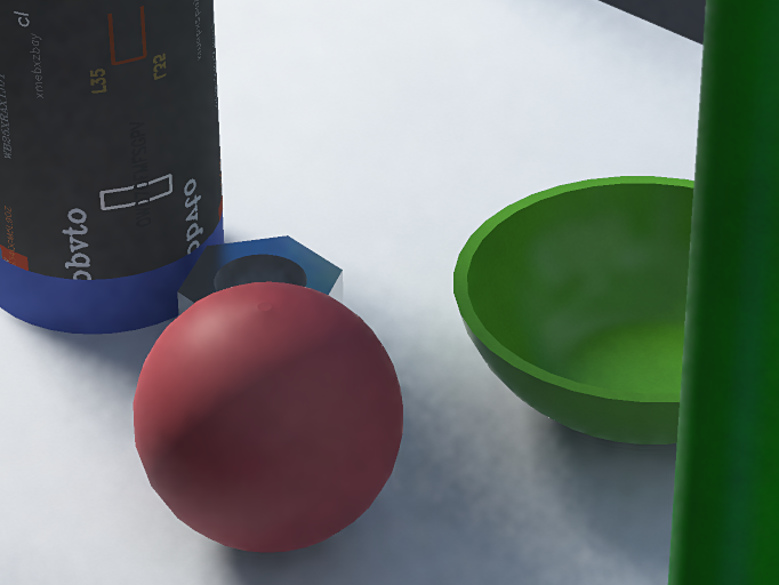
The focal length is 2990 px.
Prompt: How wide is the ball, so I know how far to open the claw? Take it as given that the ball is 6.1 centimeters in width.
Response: 6.1 centimeters

